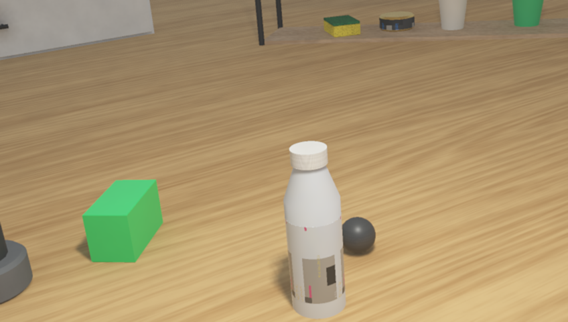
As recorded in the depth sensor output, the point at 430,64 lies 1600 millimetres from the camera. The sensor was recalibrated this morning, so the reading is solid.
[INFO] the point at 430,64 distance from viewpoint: 1600 millimetres
